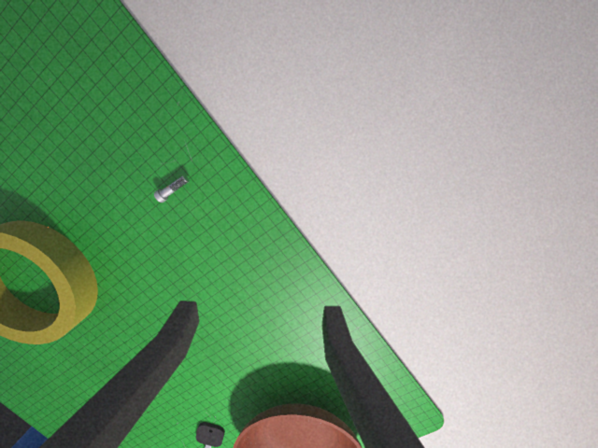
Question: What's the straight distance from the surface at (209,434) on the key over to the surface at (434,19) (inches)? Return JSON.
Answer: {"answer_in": 15.5}

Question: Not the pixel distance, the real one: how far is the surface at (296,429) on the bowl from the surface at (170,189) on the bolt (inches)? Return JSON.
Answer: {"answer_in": 10}

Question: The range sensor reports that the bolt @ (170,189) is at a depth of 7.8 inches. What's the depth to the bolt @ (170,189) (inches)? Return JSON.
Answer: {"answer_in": 7.8}

